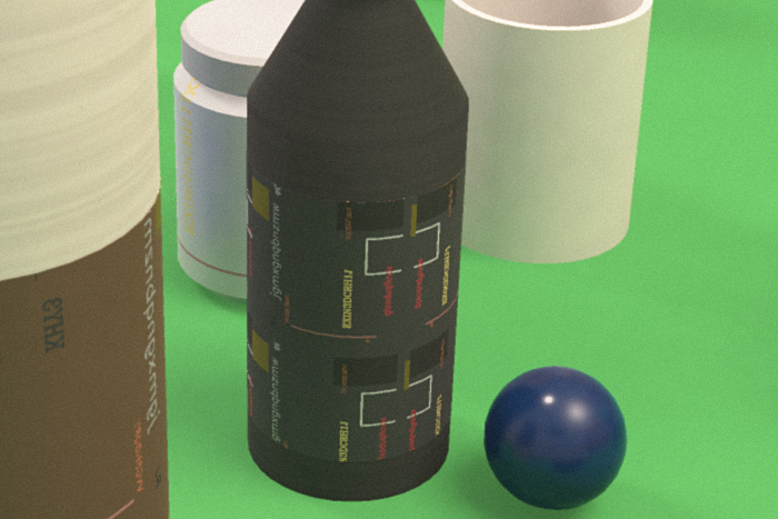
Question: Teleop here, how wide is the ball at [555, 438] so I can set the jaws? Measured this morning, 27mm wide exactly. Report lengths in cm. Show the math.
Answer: Real size ≈ 2.7 cm (your figure)
Answer: 2.7 cm
